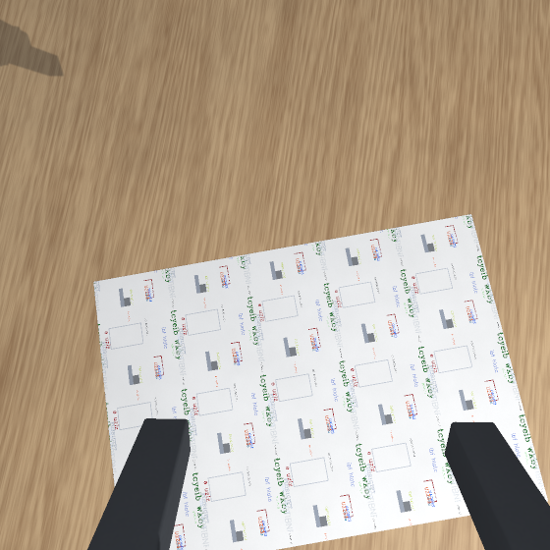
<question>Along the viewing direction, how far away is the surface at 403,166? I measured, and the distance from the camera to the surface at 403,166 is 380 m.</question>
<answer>It looks closer to 376 mm, so I'd double-check that 380 m.</answer>
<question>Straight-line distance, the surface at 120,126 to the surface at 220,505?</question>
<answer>304 mm.</answer>
